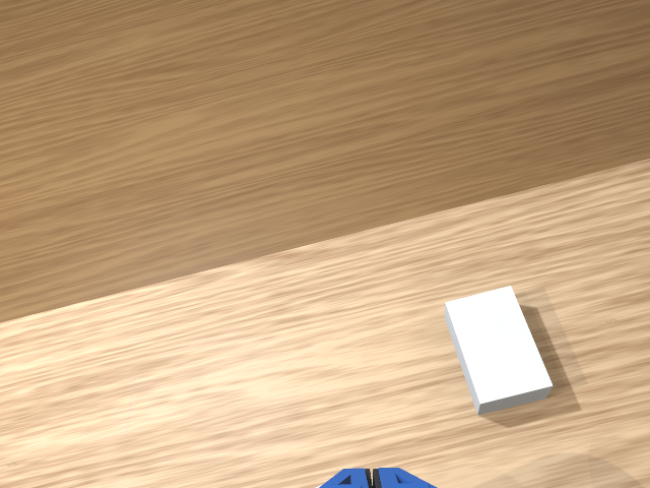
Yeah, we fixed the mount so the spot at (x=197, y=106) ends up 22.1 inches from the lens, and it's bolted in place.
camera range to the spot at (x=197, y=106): 22.1 inches
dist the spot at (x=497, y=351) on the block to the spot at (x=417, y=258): 3.9 inches
